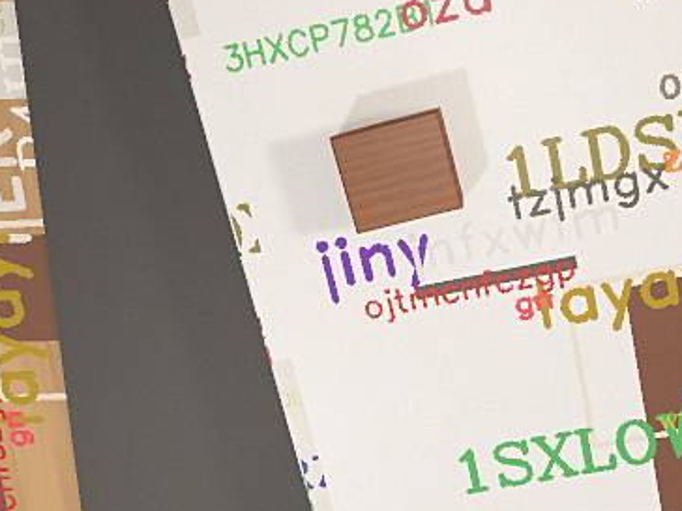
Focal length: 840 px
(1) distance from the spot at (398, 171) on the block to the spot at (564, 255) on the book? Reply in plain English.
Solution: 54 millimetres
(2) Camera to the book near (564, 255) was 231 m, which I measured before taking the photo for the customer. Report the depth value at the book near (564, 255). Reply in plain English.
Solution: It looks closer to 231 millimetres, so I'd double-check that 231 m.
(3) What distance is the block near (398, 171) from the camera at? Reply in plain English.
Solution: Close to 220 millimetres.
